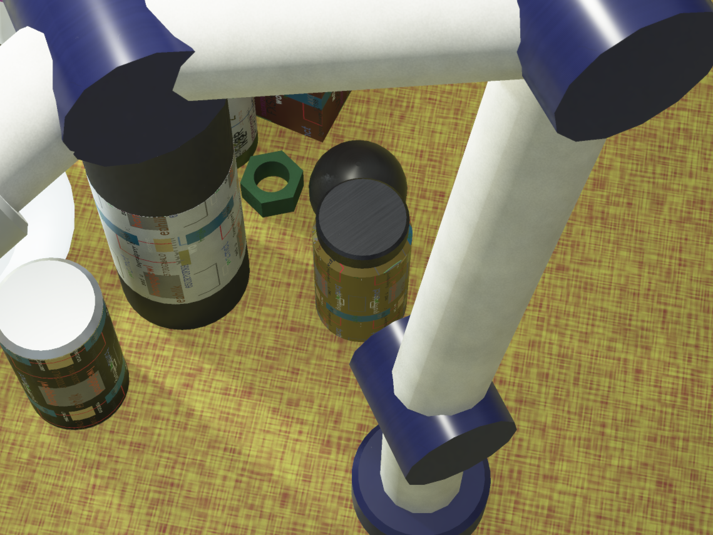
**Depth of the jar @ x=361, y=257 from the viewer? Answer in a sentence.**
The jar @ x=361, y=257 is at a depth of 85.4 cm.

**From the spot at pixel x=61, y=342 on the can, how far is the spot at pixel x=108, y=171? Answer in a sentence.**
From the spot at pixel x=61, y=342 on the can to the spot at pixel x=108, y=171 it is 10.8 cm.

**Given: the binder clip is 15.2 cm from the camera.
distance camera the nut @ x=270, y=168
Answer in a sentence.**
The z-distance from the camera to the nut @ x=270, y=168 is 100.9 cm.

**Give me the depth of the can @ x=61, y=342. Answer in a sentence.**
Relative to the camera, the can @ x=61, y=342 sits at a depth of 82.6 cm.

